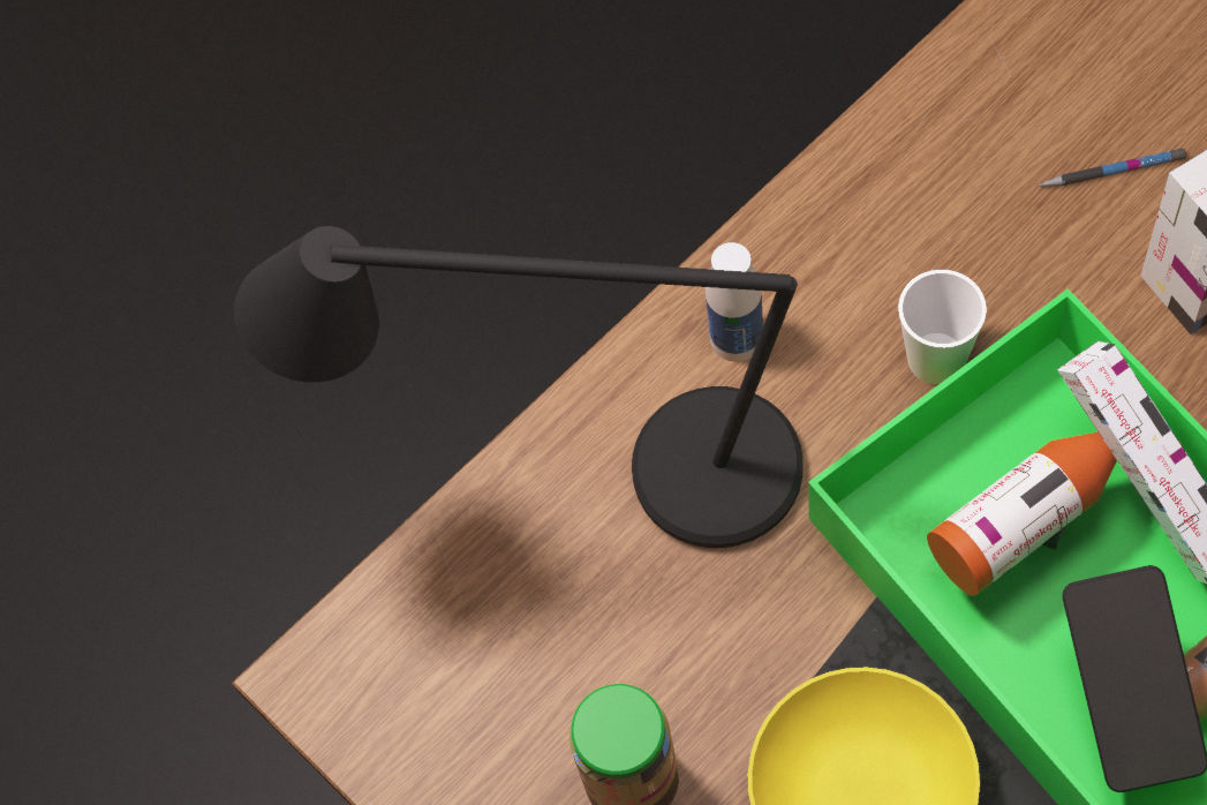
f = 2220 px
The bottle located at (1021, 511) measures 0.06 m across.
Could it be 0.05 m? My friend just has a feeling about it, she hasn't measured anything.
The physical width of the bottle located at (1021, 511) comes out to 0.06 m.
